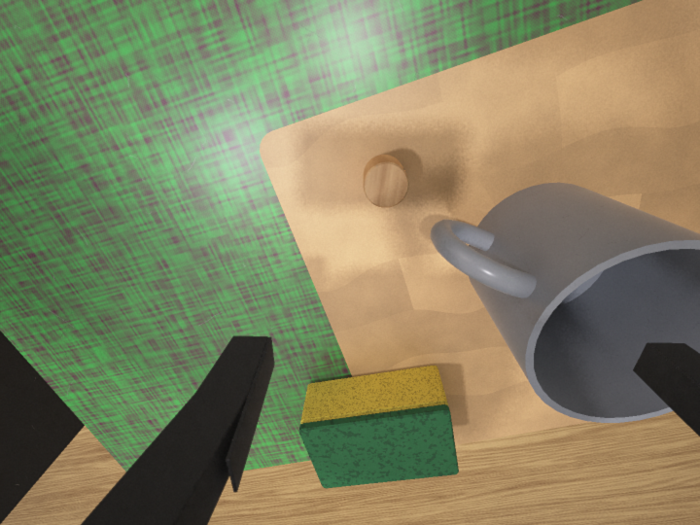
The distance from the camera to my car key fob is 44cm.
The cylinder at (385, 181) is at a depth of 15.8cm.
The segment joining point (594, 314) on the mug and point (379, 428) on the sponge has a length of 14.1cm.
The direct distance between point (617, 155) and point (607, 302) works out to 7.9cm.
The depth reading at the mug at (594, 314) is 18.9cm.
